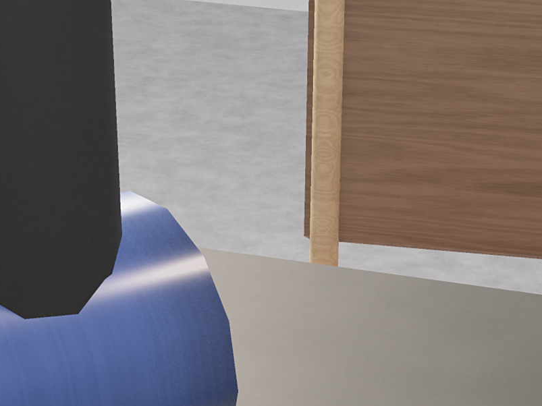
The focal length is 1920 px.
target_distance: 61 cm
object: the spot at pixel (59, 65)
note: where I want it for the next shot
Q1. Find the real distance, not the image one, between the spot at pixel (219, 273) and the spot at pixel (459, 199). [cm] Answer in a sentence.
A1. From the spot at pixel (219, 273) to the spot at pixel (459, 199) it is 65.4 cm.

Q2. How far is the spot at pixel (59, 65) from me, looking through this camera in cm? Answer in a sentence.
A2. The camera is separated from the spot at pixel (59, 65) by 58.2 cm.

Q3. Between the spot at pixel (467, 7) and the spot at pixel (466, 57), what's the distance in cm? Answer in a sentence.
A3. The spot at pixel (467, 7) and the spot at pixel (466, 57) are 4.8 cm apart.

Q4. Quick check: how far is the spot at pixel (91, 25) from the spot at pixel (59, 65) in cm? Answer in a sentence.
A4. The distance from the spot at pixel (91, 25) to the spot at pixel (59, 65) is 1.8 cm.

